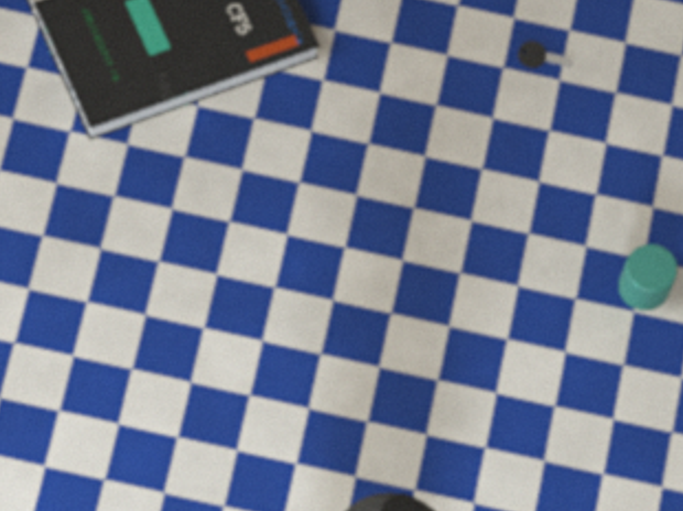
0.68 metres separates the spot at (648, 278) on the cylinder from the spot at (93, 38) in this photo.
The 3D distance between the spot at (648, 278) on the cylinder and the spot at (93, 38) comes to 0.68 metres.
